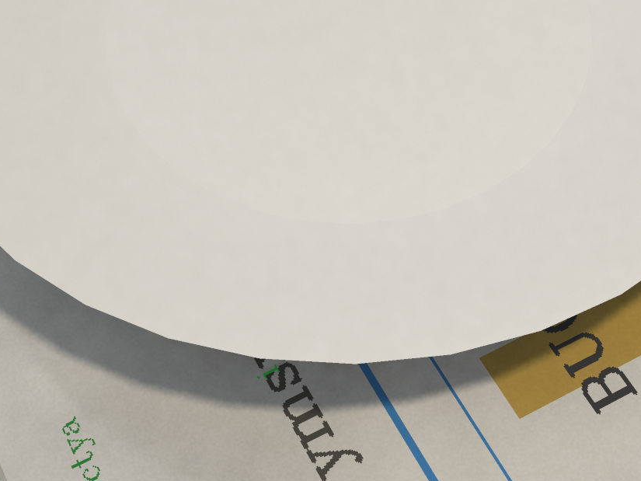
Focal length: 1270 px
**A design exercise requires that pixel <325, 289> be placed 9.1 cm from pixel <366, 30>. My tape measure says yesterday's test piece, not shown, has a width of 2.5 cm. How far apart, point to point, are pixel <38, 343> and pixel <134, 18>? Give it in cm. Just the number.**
9.2

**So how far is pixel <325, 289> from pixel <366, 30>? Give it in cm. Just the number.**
8.3

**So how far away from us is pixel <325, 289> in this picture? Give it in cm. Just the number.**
27

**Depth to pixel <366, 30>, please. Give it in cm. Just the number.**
32.2

